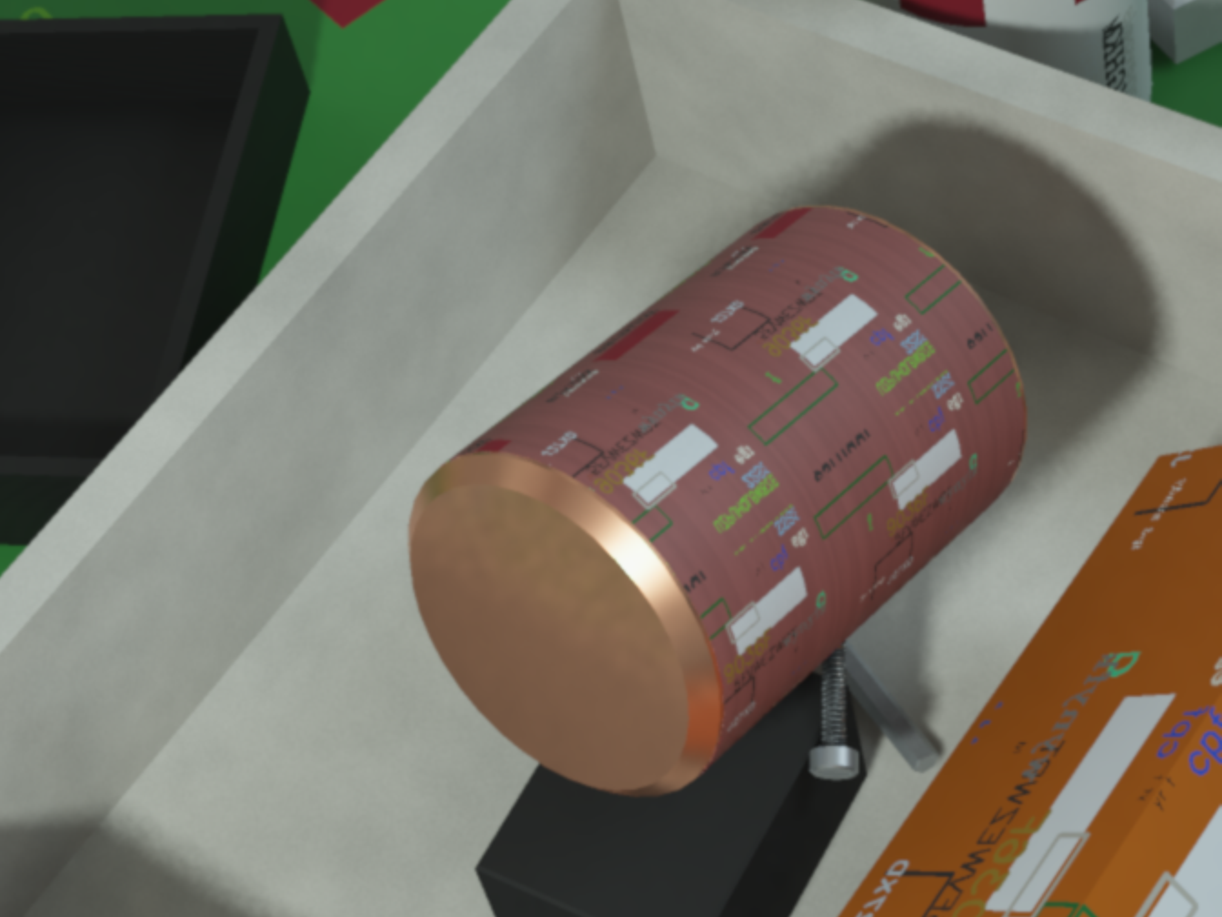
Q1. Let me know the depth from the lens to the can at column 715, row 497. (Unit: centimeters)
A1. approximately 54.2 cm

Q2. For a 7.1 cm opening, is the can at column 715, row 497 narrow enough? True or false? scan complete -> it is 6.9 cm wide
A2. true

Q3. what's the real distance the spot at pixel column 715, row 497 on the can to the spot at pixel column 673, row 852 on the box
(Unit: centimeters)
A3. approximately 9.1 cm

